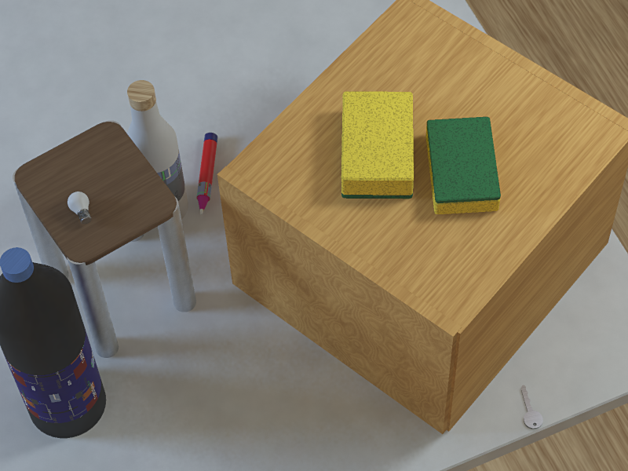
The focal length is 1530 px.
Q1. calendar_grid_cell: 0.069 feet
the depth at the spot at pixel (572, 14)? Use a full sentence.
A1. The camera is separated from the spot at pixel (572, 14) by 10 feet.

